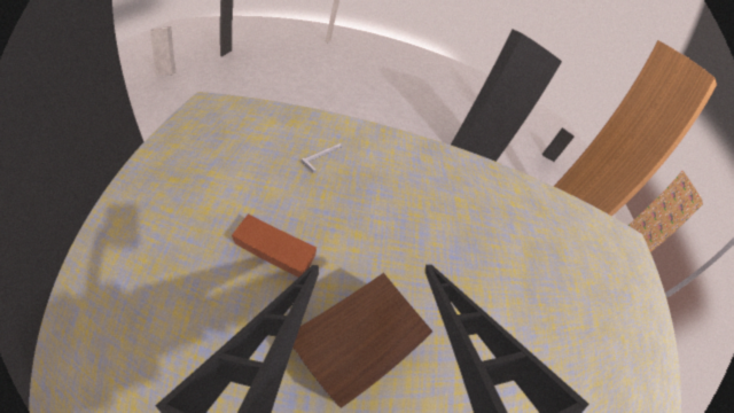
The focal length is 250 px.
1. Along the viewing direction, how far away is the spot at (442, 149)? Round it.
About 0.33 m.
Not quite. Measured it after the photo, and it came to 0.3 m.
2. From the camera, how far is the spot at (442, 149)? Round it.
0.3 m.
